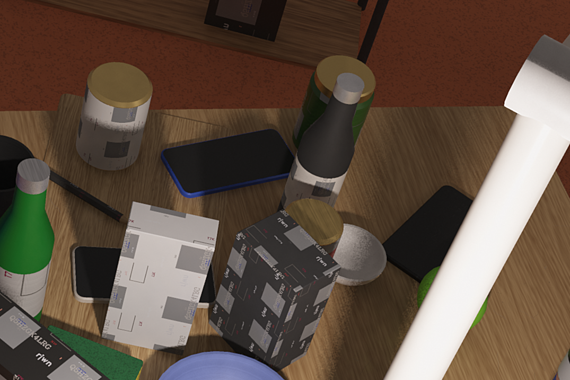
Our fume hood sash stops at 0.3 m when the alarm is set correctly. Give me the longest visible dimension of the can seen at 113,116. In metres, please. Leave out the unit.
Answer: 0.13
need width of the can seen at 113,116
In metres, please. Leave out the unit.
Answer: 0.07
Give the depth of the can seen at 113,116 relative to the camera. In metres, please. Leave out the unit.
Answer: 1.62
